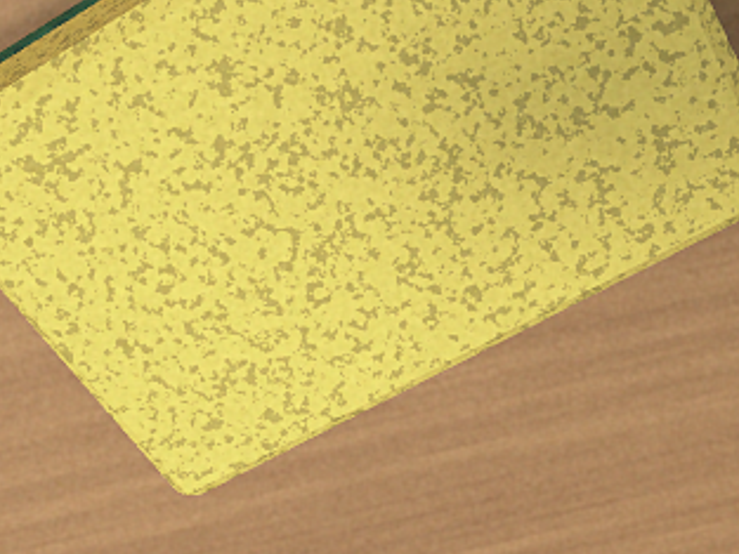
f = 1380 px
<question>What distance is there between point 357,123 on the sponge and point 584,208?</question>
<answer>2.8 cm</answer>
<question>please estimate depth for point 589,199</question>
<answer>16.1 cm</answer>
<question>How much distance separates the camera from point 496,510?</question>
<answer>21.4 cm</answer>
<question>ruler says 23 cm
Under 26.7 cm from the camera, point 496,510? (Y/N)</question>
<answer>Y</answer>
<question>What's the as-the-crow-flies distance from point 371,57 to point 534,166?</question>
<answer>2.4 cm</answer>
